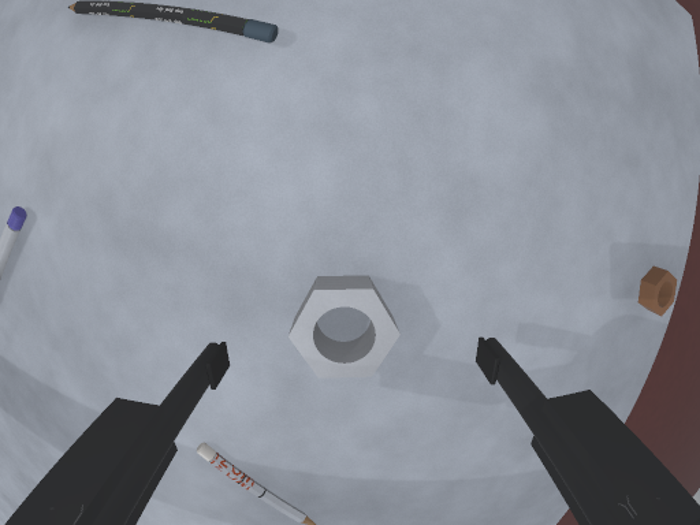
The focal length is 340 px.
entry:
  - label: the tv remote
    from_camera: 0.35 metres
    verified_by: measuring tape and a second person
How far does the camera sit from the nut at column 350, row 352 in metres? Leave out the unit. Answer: 0.142
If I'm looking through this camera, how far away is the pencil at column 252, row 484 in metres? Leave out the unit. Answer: 0.166
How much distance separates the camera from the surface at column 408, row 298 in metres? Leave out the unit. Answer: 0.149
